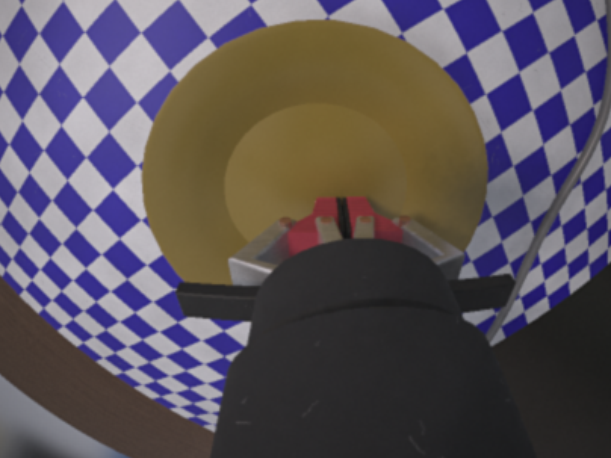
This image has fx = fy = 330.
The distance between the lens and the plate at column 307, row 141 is 13.2 cm.
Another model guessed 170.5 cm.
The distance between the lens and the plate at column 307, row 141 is 13.2 cm.
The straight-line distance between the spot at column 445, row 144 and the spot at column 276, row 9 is 8.6 cm.
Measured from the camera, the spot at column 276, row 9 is 10.5 cm away.
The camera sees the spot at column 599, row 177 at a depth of 14.8 cm.
